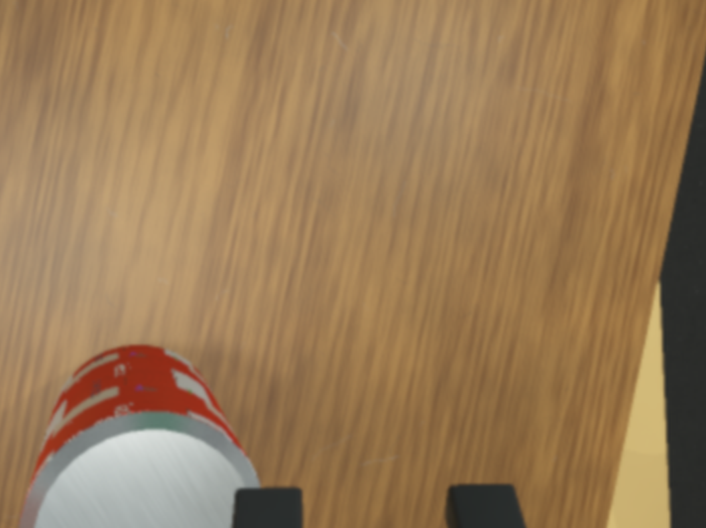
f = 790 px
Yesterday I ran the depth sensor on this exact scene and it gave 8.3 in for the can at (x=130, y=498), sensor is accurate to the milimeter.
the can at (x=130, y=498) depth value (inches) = 8.3
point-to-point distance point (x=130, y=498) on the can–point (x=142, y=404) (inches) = 1
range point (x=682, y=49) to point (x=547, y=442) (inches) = 8.1
